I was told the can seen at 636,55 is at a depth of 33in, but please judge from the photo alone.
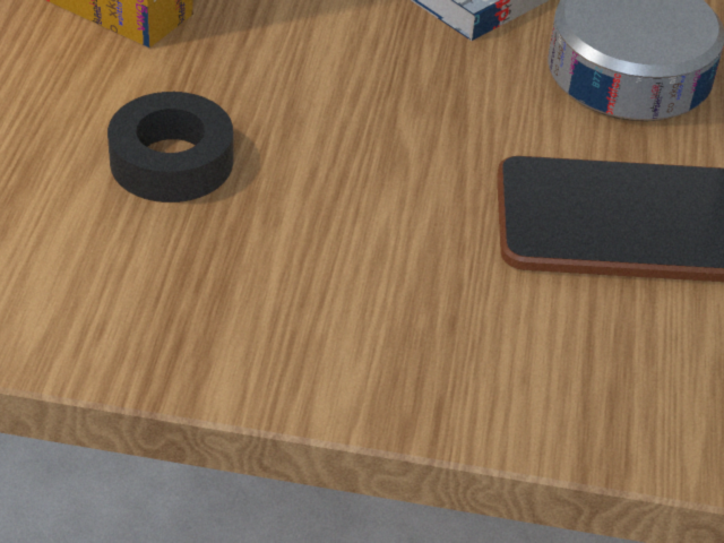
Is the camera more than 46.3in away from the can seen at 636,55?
no
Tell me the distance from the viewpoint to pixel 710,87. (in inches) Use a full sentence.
Relative to the camera, pixel 710,87 sits at a depth of 31in.
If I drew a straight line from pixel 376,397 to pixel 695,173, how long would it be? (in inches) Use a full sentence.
The vector from pixel 376,397 to pixel 695,173 has a length of 8.1in.
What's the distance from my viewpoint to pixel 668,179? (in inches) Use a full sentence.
Pixel 668,179 sits 29in from the camera.
